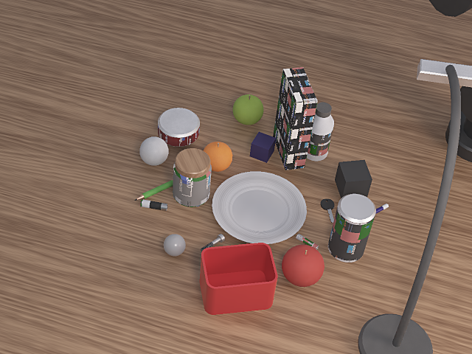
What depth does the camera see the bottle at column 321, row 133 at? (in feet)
~5.4 feet

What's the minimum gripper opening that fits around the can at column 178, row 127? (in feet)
~0.3 feet

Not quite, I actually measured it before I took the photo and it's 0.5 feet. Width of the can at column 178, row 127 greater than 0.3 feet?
Yes

